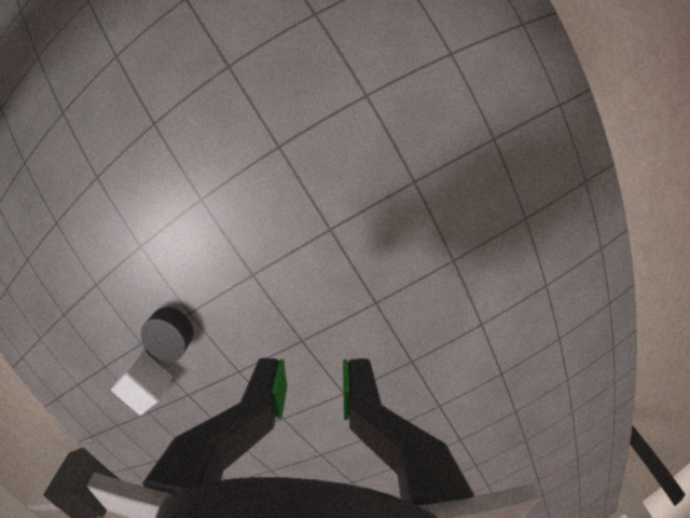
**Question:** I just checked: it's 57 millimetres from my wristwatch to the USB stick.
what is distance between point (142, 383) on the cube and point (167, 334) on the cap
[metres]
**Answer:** roughly 0.049m

